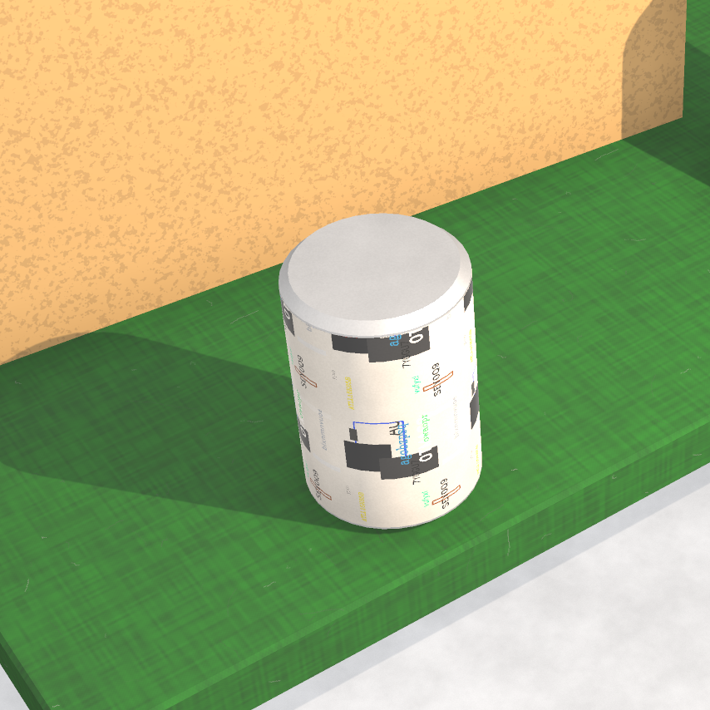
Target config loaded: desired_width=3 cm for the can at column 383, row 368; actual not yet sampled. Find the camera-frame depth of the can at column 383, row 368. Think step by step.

True span ≈ 7.2 cm
Opposite edges: (291, 376), (477, 366)
Span in pixels = √((477 − 291)² + (376 − 366)²) = 186 px
Focal length ≈ 1880 px
Distance = focal length × true span / span in pixels = 1880 × 7.2 / 186 = 72.8 cm
